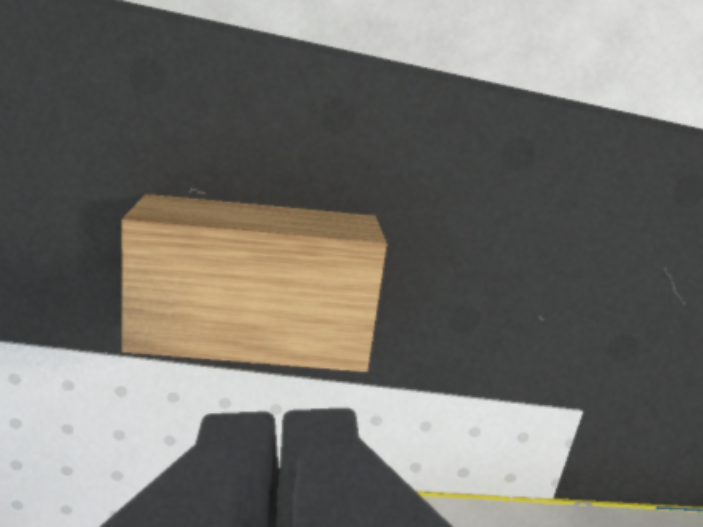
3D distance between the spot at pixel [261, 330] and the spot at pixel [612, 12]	75 centimetres
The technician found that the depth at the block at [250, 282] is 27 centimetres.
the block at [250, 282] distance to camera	27 centimetres
